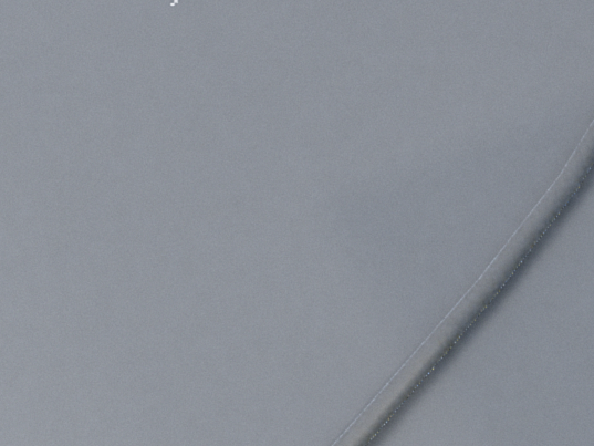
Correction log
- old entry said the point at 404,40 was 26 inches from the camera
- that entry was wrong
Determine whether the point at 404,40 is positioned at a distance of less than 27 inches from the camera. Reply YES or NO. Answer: YES
